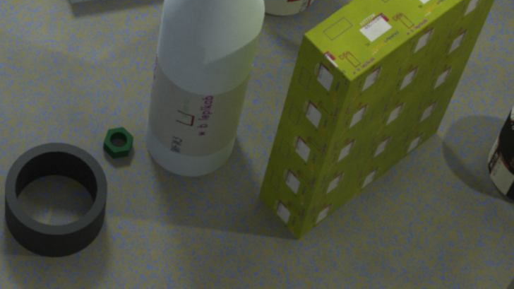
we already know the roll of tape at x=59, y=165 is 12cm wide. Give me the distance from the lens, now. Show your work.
True size ≈ 12.0 cm (as stated)
Edge pixels: (5, 199), (106, 199)
Size in pixels = 106 - 5 = 101 px
Focal length ≈ 1640 px
Distance from the camera = focal length × true size / size in pixels = 1640 × 12.0 / 101 = 194.9 cm
